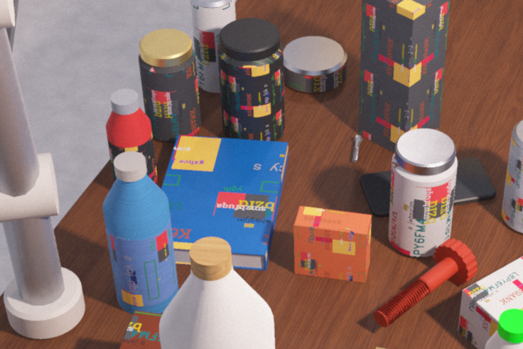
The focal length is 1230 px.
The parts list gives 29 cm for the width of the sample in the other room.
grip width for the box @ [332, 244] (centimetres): 8
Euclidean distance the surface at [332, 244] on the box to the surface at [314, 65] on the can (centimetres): 34
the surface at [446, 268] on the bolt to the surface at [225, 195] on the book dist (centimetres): 27
